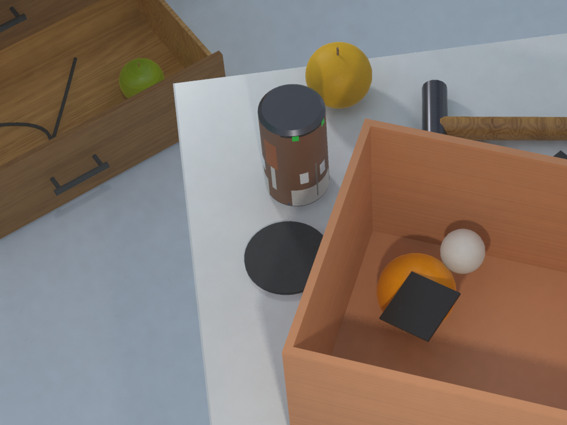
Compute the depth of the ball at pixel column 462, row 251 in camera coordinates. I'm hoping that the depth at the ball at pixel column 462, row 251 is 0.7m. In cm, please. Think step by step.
Physical size ≈ 4.2 cm
Edges: (446, 235), (478, 267)
Size in the image = √((478 - 446)² + (267 - 235)²) = 45 px
Focal length ≈ 1590 px
Depth = focal length × physical size / size in the image = 1590 × 4.2 / 45 = 148.4 cm
